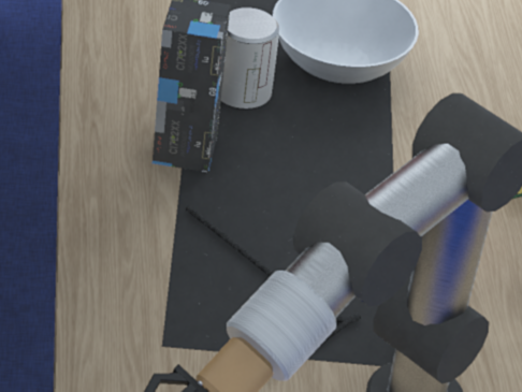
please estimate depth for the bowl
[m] 2.4 meters
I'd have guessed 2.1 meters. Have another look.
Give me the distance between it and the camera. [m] 2.4 meters
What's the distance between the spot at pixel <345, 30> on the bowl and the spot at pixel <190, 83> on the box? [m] 0.4 meters
